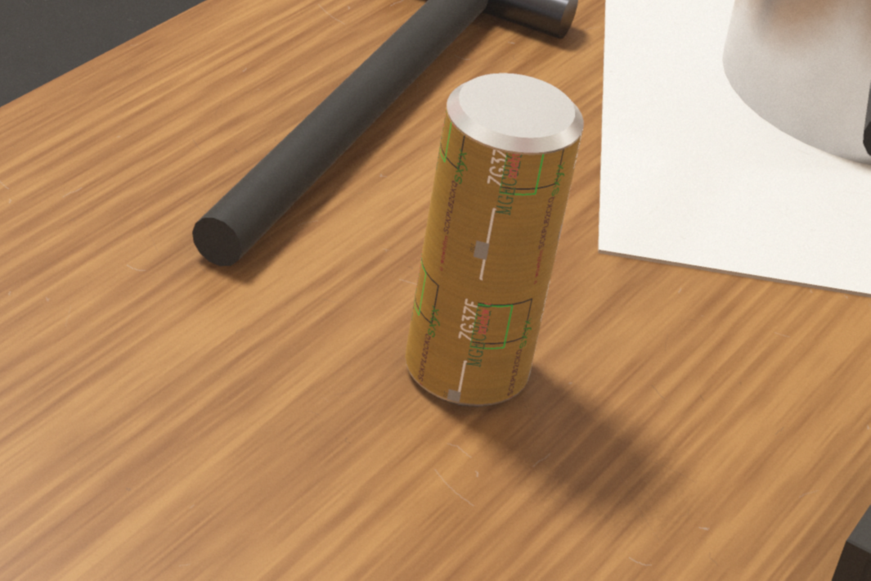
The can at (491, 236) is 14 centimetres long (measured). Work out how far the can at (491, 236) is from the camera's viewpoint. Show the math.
Real size ≈ 14.0 cm, as given
Opposite edges: (466, 405), (521, 75)
Size in pixels = √((521 - 466)² + (405 - 75)²) = 335 px
Focal length ≈ 1910 px
Depth = focal length · real size / size in pixels = 1910 · 14.0 / 335 = 79.8 cm
